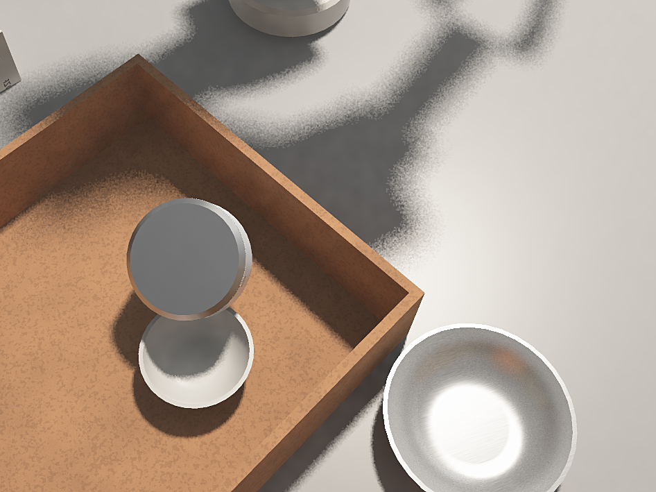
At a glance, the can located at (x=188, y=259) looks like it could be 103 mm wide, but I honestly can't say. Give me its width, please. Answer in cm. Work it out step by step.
Depth ≈ 55.5 cm
Edges: (127, 259), (252, 259)
Size in pixels = 252 − 127 = 125 px
Focal length ≈ 800 px
Real size = depth × size in pixels ÷ focal length = 55.5 × 125 ÷ 800 = 8.7 cm
